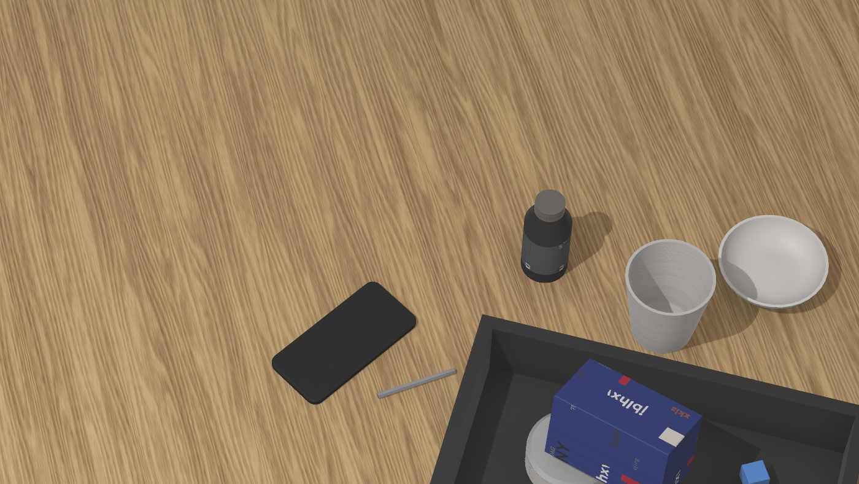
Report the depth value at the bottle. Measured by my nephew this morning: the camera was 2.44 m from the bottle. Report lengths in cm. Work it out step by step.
Depth = 244.0 cm, as given
No estimate is needed, so the answer is 244.0 cm.
